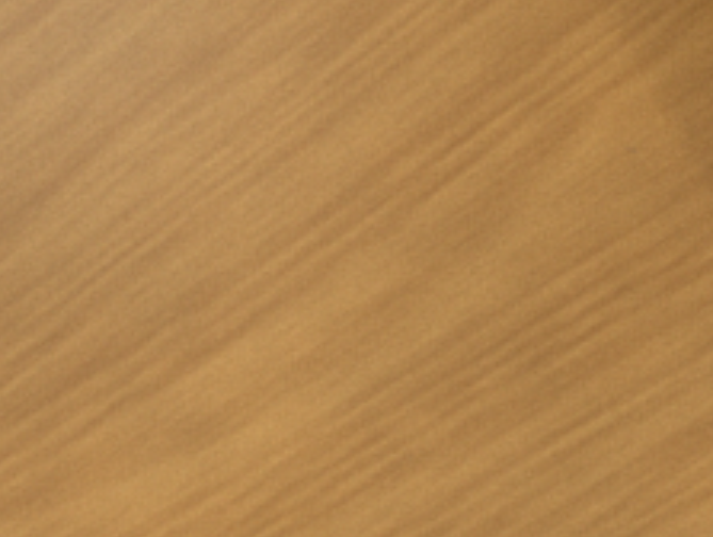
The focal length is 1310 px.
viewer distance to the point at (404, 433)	21 cm
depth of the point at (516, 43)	19 cm
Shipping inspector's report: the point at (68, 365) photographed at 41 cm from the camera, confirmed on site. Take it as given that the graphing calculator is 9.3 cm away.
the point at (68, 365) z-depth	41 cm
